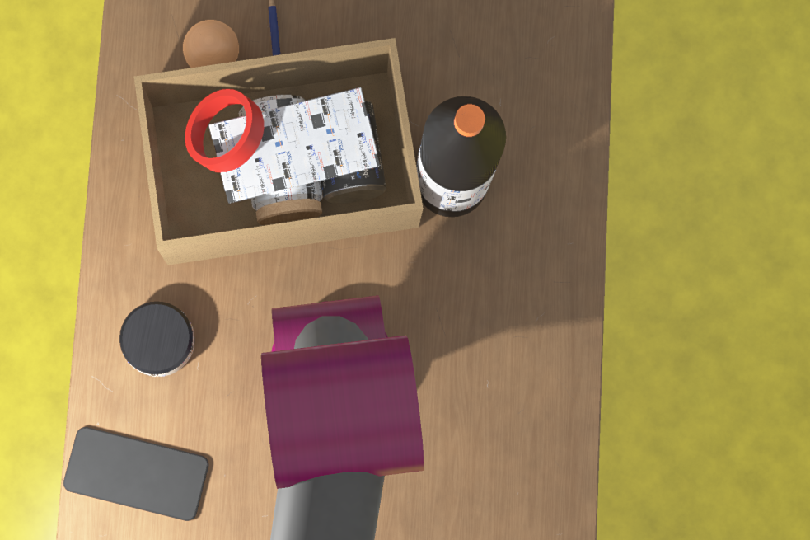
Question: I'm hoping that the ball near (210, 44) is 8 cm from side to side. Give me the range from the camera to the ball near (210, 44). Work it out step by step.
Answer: Actual size: about 6.4 cm
Edge pixels: (183, 46), (237, 38)
Size in the image = sqrt((237 - 183)^2 + (46 - 38)^2) = 55 px
Focal length: about 1720 px
Distance = focal length * actual size / size in the image = 1720 * 6.4 / 55 = 200.1 cm
